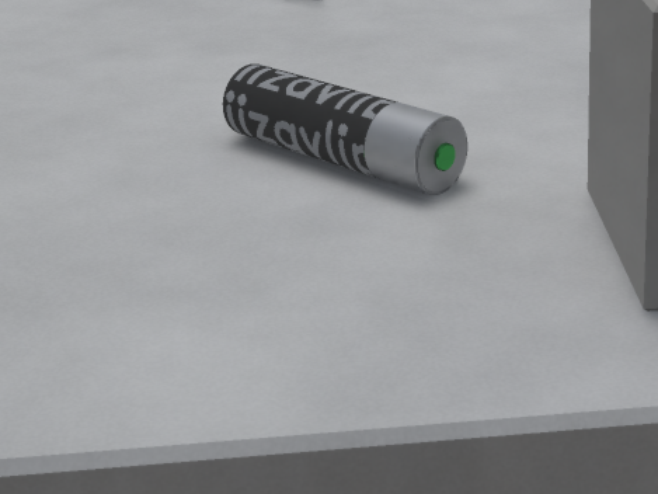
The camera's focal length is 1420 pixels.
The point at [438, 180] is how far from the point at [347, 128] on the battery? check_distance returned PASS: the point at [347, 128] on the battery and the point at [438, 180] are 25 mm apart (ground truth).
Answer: That's given as 25 mm.
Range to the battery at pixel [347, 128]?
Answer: The camera is 330 mm from the battery at pixel [347, 128].
